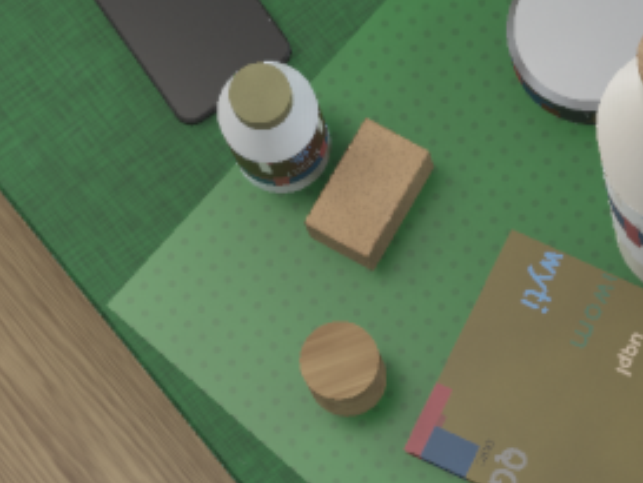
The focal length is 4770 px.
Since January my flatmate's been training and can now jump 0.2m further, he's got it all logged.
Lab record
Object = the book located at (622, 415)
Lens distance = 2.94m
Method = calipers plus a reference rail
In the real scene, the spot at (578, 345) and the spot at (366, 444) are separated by 0.15m, point to point.
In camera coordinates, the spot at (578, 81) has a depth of 2.96m.
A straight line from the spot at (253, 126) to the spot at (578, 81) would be 0.21m long.
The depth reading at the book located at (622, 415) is 2.94m.
